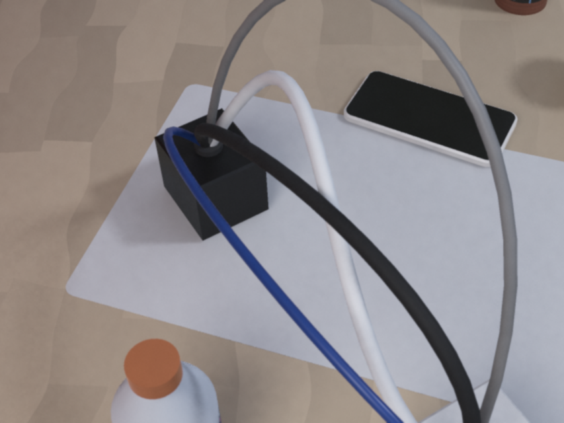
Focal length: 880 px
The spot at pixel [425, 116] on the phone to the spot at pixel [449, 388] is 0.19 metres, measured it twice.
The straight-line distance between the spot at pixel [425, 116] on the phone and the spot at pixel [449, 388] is 0.19 metres.
